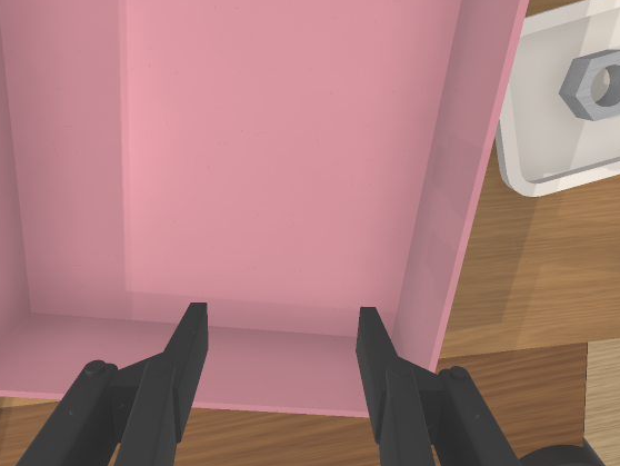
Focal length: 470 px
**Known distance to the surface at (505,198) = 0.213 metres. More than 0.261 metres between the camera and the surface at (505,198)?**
No

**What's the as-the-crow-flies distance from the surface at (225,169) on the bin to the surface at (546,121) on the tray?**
About 0.139 metres

